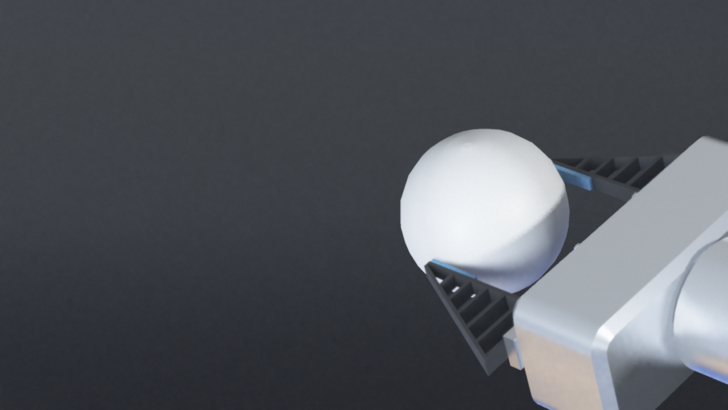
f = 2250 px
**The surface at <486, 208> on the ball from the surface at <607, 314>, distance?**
~9.1 centimeters

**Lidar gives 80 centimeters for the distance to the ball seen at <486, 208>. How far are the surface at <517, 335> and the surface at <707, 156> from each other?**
~9.7 centimeters

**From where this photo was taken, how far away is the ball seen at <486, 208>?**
80 centimeters

